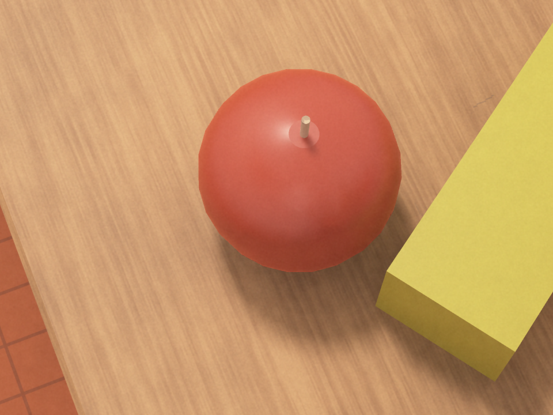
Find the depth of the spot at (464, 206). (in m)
about 0.465 meters
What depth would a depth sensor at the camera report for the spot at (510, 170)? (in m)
about 0.469 meters
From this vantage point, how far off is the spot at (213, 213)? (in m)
about 0.463 meters
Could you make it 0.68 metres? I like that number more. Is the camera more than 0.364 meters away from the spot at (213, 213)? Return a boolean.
true
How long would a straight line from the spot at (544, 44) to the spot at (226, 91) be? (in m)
about 0.104 meters
